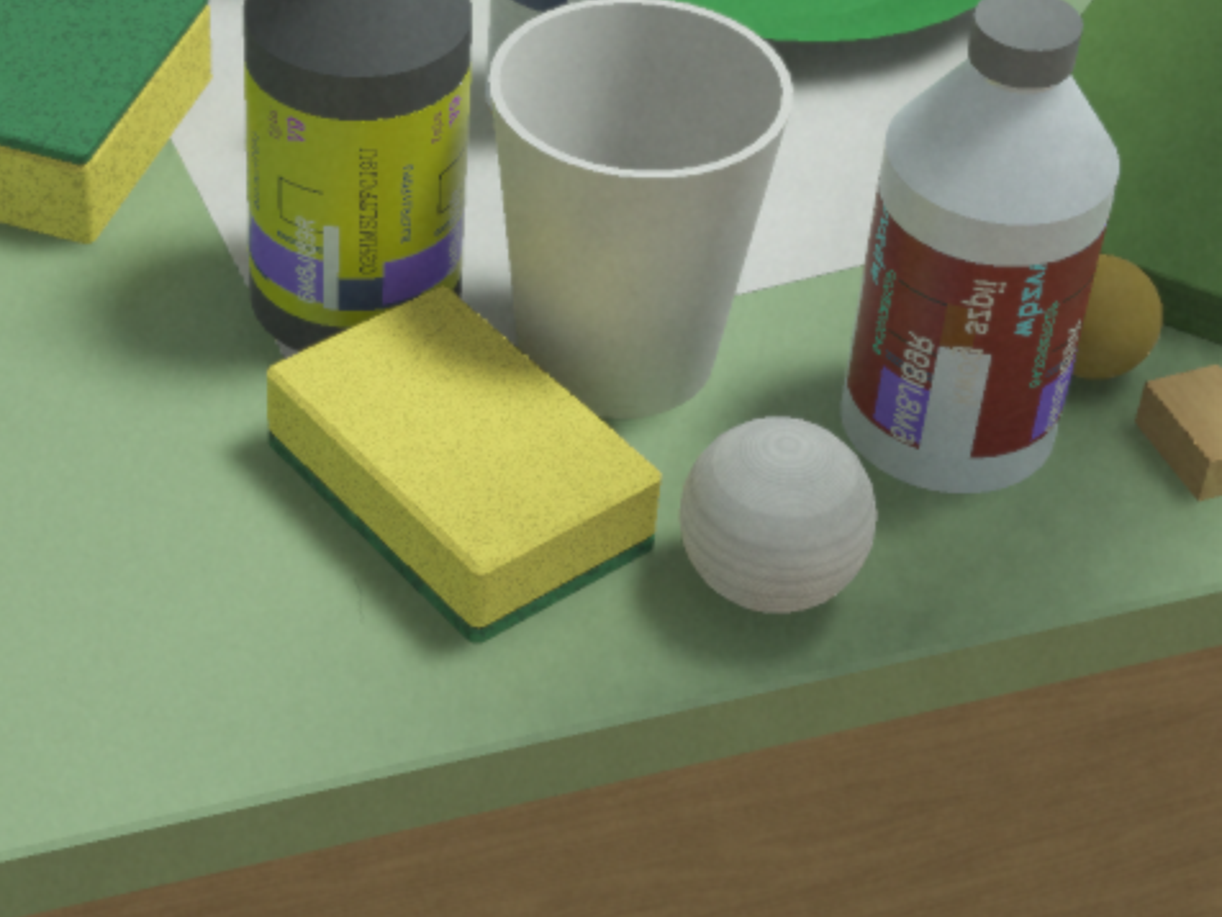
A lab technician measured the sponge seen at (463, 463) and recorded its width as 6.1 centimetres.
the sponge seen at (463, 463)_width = 6.1 centimetres
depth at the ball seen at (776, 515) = 64.8 centimetres
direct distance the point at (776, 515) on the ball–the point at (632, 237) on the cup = 7.8 centimetres
